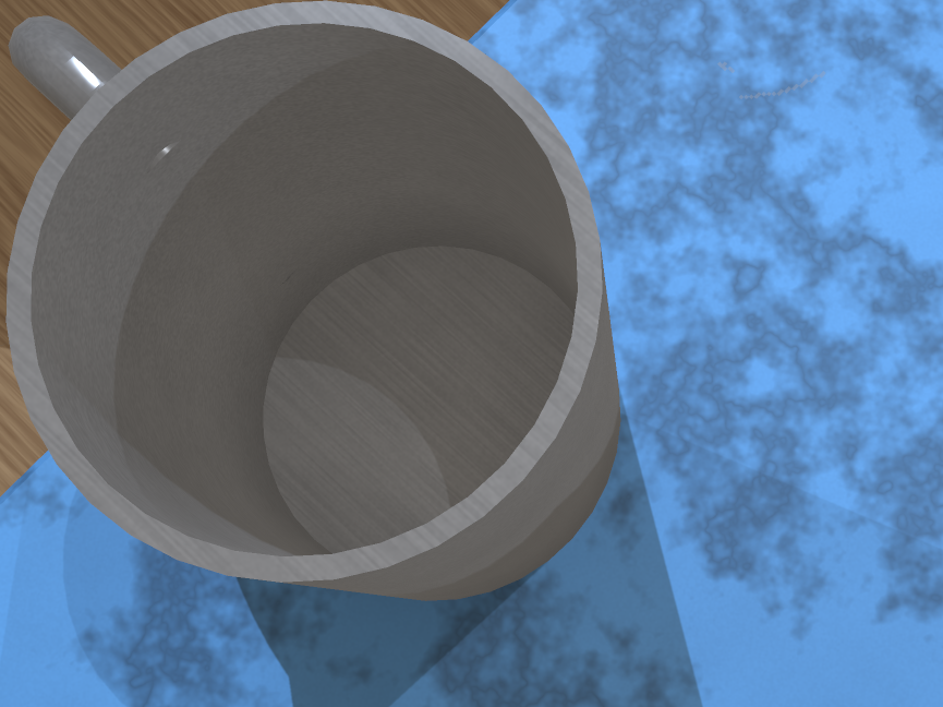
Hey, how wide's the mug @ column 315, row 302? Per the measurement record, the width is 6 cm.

6 cm

